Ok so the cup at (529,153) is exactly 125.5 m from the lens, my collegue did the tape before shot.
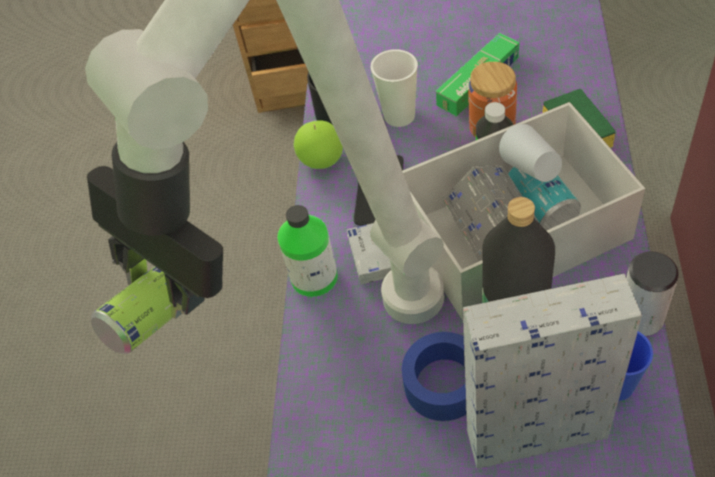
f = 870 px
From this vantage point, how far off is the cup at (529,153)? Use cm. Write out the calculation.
125.5 m can't be right, so I'll go by the picture.
Real span ≈ 5.5 cm
Edges: (517, 167), (544, 140)
Apparent span = √((544 - 517)² + (167 - 140)²) = 38 px
Distance from the camera = focal length · real span / apparent span = 870 · 5.5 / 38 = 125.9 cm
